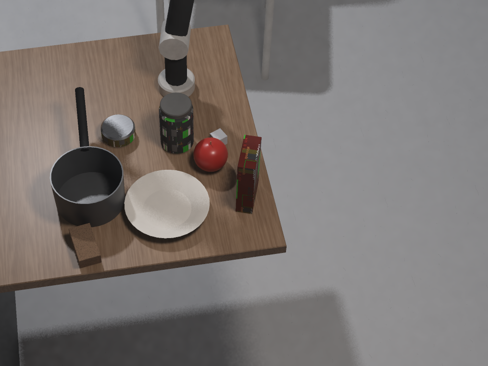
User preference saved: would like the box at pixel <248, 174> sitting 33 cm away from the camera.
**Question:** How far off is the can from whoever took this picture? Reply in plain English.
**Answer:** 246 cm or so.

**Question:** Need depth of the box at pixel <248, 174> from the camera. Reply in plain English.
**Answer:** I'd say 223 cm.

